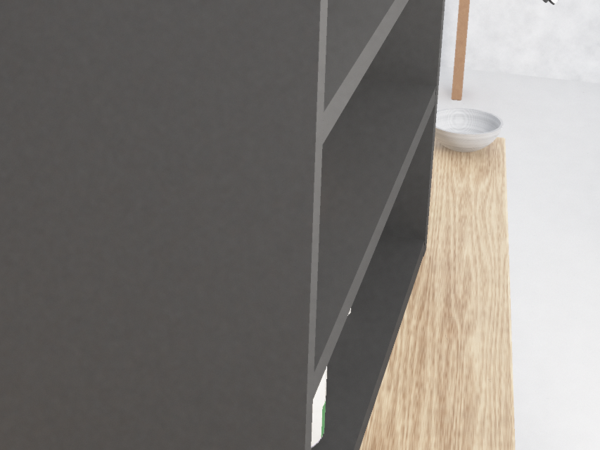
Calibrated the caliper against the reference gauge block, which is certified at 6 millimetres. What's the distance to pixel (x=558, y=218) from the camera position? 3117 millimetres
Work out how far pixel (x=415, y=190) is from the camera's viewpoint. 1183 millimetres
